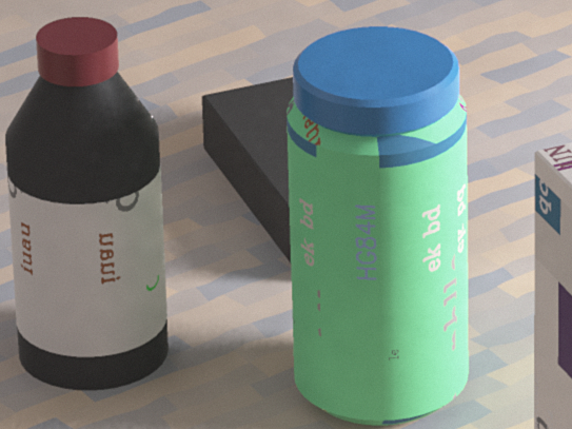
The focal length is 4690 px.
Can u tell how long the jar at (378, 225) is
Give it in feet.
0.5
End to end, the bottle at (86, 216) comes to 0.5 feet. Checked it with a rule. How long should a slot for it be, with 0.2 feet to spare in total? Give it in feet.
0.7
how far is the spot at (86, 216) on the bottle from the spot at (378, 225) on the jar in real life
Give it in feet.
0.4
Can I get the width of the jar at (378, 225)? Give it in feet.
0.2
